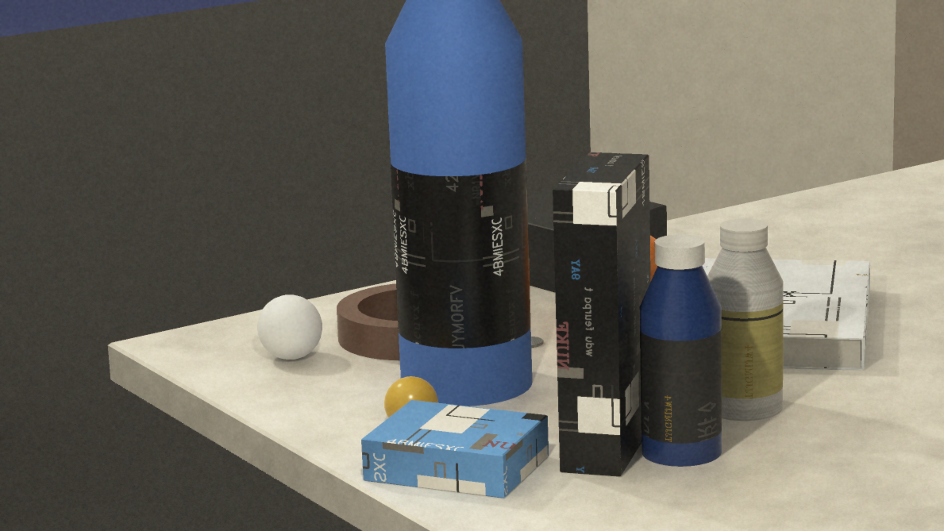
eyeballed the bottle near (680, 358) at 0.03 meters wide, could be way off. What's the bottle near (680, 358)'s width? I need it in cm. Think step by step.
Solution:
Distance ≈ 146.1 cm
Edges: (640, 350), (721, 350)
Size in the image = 721 − 640 = 81 px
Focal length ≈ 2430 px
Actual size = distance × size in the image / focal length = 146.1 × 81 / 2430 = 4.9 cm
